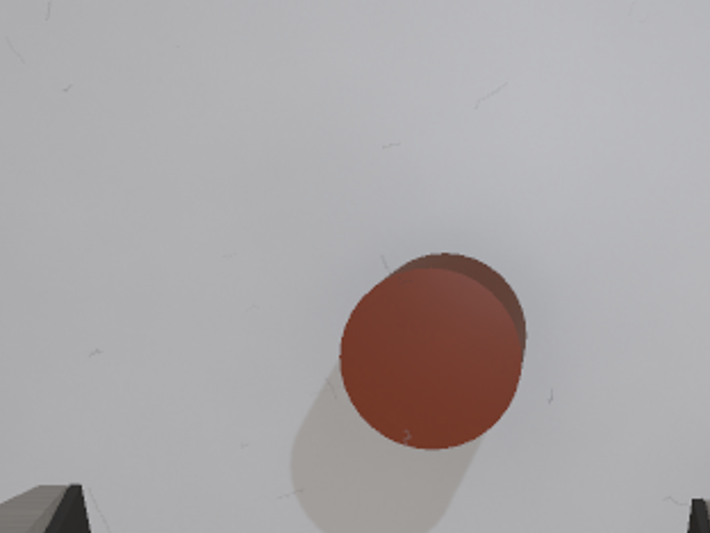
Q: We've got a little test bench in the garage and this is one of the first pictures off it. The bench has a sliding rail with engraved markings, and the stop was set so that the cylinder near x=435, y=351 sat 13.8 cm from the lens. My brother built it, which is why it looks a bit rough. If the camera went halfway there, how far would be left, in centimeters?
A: 6.9 cm
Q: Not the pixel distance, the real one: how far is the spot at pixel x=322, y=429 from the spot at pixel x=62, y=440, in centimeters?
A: 4.1 cm
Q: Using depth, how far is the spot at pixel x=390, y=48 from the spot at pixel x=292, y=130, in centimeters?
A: 1.9 cm
